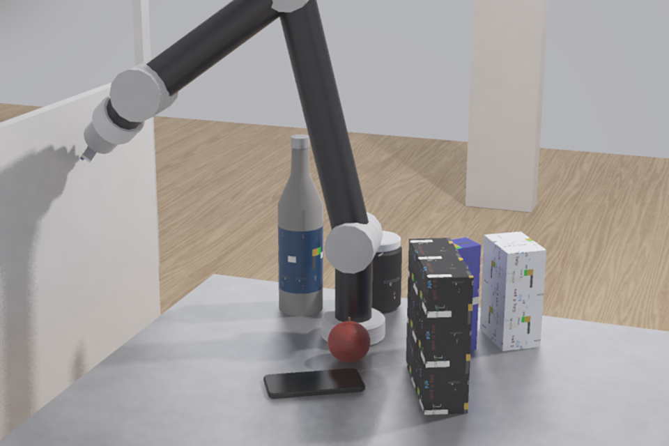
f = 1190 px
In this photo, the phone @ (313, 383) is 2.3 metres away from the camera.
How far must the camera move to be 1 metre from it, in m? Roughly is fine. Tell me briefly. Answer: That comes to 1.3 metres.
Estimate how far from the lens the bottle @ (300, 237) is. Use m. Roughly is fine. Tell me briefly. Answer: Depth: 2.6 metres.
